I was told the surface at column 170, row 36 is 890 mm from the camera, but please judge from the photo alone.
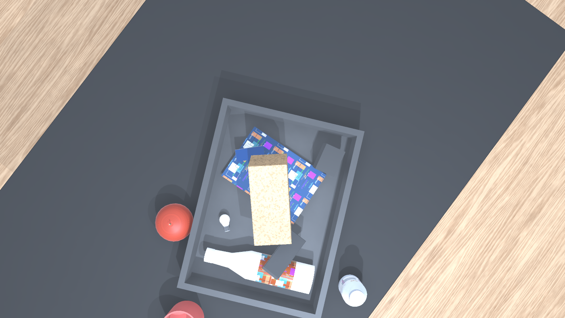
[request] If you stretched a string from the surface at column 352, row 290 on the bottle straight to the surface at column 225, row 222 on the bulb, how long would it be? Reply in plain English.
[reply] Just about 302 mm.
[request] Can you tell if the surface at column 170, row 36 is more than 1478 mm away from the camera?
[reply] No
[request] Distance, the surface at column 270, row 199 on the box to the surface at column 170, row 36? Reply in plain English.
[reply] Estimated: 448 mm.
